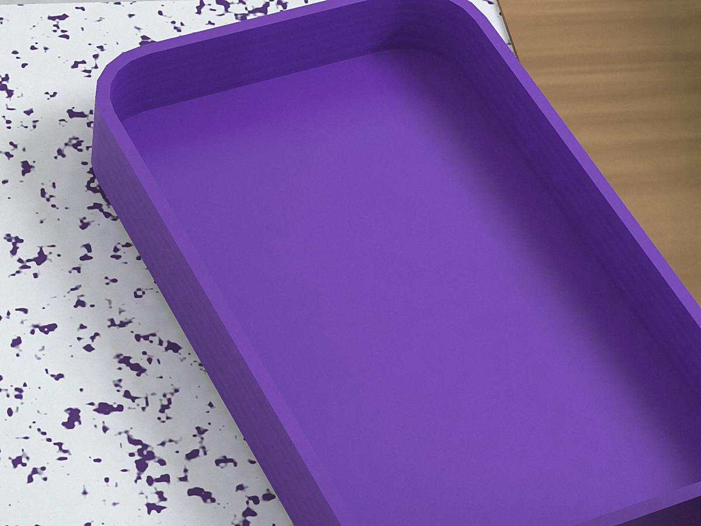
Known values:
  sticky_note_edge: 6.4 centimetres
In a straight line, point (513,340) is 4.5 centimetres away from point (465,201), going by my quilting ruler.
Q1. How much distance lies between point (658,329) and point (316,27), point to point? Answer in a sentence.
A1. I get 11.8 centimetres.

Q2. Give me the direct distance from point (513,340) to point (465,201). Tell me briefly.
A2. Straight line: 4.5 centimetres.

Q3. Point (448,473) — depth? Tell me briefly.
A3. 56.9 centimetres from the camera.

